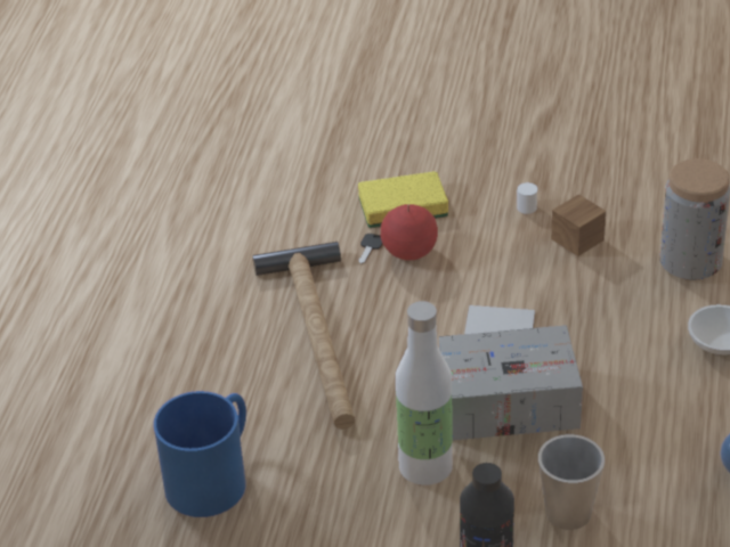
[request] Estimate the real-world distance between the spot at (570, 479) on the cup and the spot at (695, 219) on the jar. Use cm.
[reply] Close to 40 centimetres.
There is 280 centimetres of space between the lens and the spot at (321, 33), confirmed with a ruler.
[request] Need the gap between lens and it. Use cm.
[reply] It's 280 centimetres.
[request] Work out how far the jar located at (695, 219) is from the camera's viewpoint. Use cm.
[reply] That's 223 centimetres.
